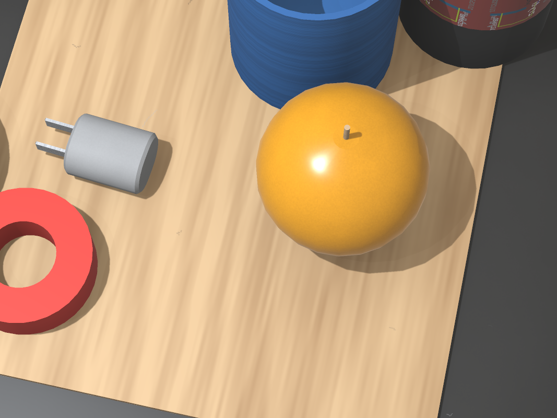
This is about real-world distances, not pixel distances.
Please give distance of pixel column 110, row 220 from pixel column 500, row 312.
roughly 18.8 cm

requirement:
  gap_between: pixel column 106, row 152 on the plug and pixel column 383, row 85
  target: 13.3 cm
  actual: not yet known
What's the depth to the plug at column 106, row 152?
It's 64.7 cm away.

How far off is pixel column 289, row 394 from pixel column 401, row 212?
Straight line: 9.8 cm.

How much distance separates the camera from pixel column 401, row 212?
Depth: 60.8 cm.

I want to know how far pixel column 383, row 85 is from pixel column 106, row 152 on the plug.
Estimated: 14.1 cm.

